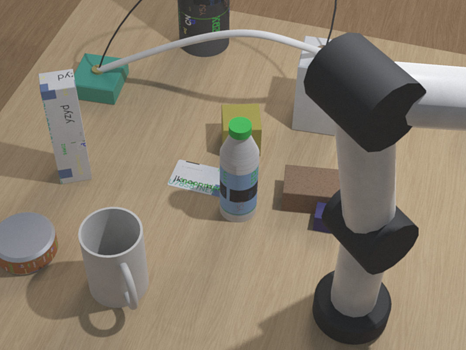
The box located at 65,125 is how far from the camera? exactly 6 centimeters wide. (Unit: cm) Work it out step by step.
Actual span = 6.0 cm (from the question)
Edge pixels: (48, 129), (82, 123)
Span in pixels = √((82 - 48)² + (129 - 123)²) = 35 px
Focal length ≈ 780 px
Distance from the camera = focal length · actual span / span in pixels = 780 · 6.0 / 35 = 133.7 cm
